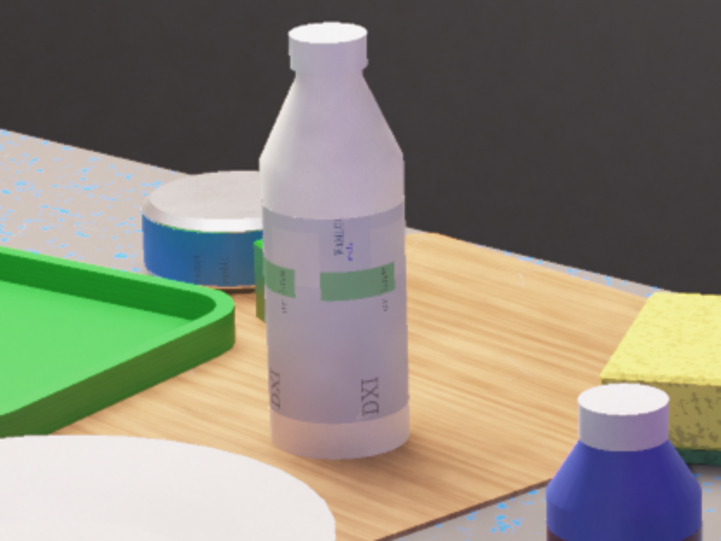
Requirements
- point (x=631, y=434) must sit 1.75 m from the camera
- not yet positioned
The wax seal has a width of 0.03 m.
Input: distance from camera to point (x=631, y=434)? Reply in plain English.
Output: 1.28 m or so.
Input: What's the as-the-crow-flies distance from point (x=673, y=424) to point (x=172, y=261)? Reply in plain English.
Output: About 0.31 m apart.
